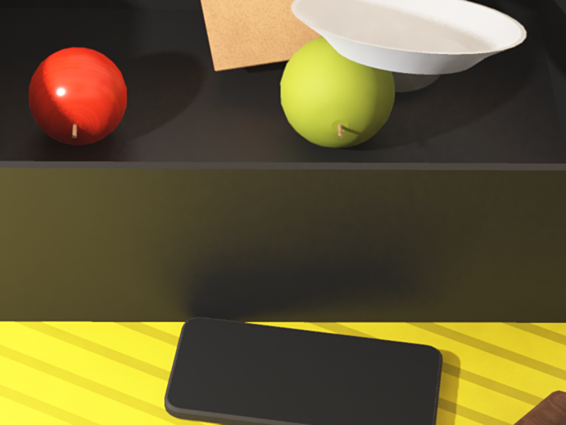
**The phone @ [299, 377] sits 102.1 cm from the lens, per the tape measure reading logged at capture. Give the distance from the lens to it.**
102.1 cm

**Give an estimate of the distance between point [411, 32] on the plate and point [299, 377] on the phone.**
25.1 cm

